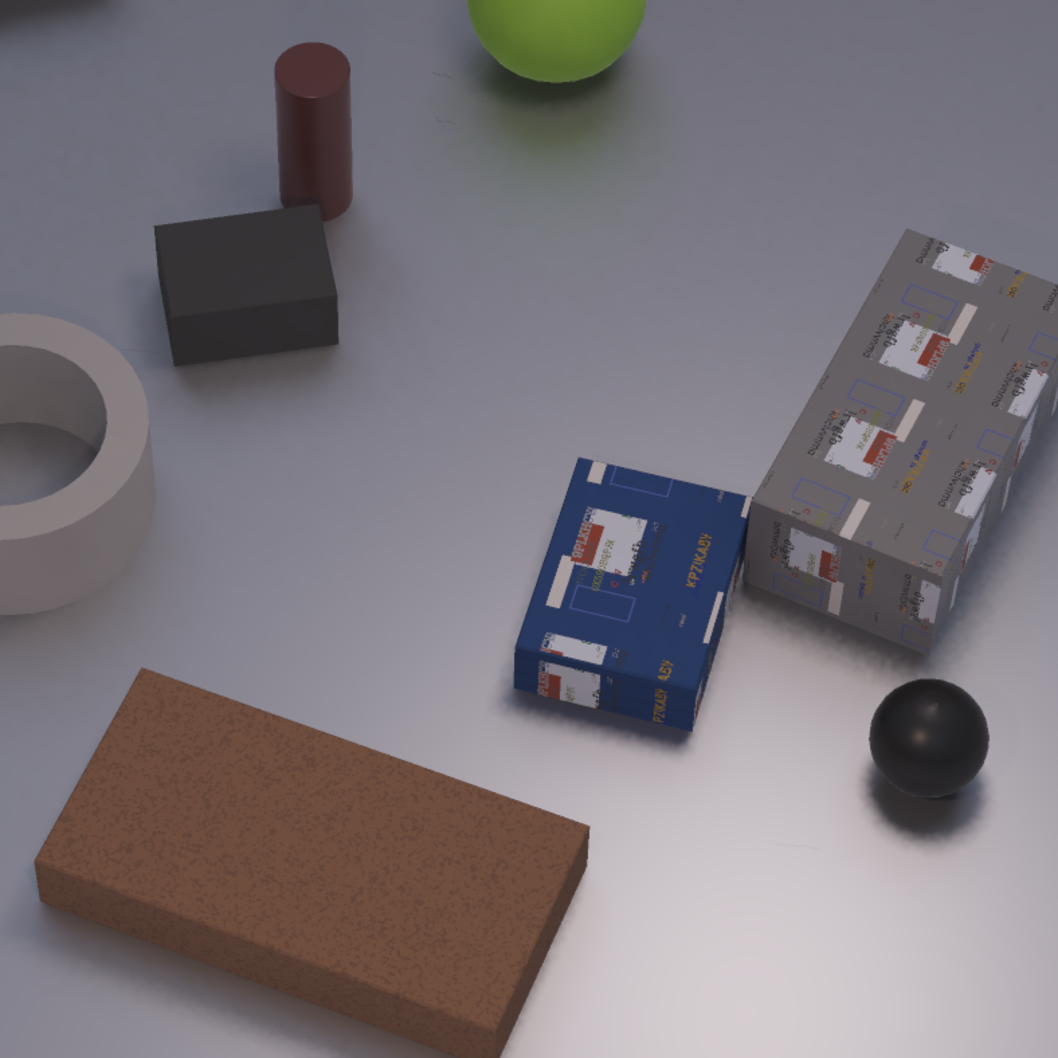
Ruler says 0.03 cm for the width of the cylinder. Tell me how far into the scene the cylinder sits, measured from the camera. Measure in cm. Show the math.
0.03 cm can't be right, so I'll go by the picture.
True size ≈ 2.9 cm
Edges: (277, 133), (351, 130)
Size in pixels = √((351 − 277)² + (133 − 130)²) = 74 px
Focal length ≈ 3820 px
Depth = focal length × true size ÷ size in pixels = 3820 × 2.9 ÷ 74 = 149.7 cm
